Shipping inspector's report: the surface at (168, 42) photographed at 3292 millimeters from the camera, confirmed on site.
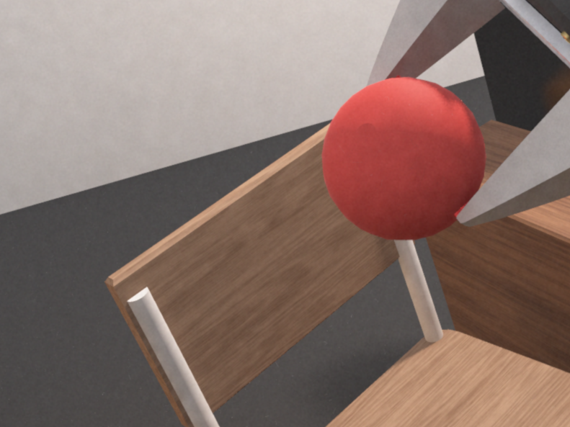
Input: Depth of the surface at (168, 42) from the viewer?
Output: 3292 millimeters.
